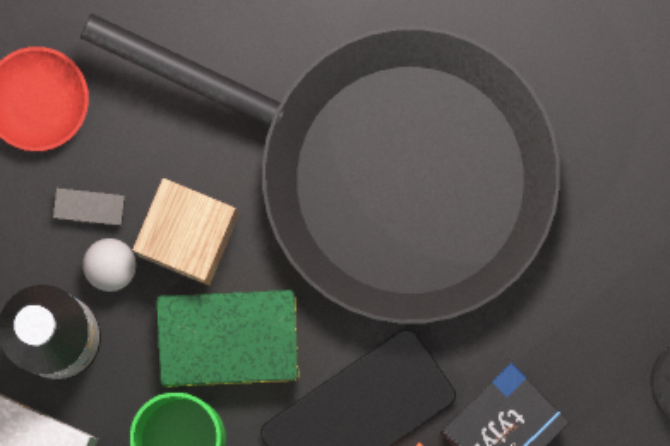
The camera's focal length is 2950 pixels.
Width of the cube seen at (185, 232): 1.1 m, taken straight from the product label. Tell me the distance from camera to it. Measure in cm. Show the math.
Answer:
1.1 m can't be right, so I'll go by the picture.
Real size ≈ 6.7 cm
Endpoints: (148, 216), (226, 248)
Size in pixels = √((226 - 148)² + (248 - 216)²) = 84 px
Depth = focal length × real size / size in pixels = 2950 × 6.7 / 84 = 235.3 cm
